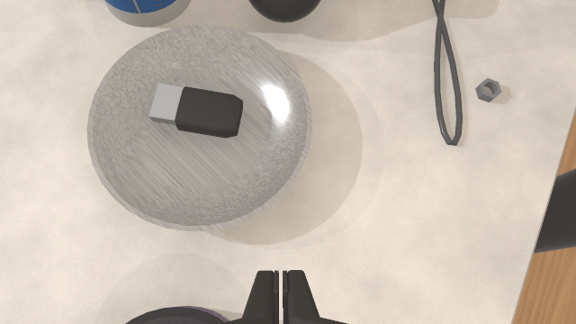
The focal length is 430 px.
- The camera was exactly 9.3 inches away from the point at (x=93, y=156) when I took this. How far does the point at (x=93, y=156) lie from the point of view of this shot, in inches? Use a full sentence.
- The camera sees the point at (x=93, y=156) at a depth of 9.3 inches.
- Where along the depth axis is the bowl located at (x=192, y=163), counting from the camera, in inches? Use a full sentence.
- Seen from the camera, the bowl located at (x=192, y=163) lies at a depth of 10.1 inches.
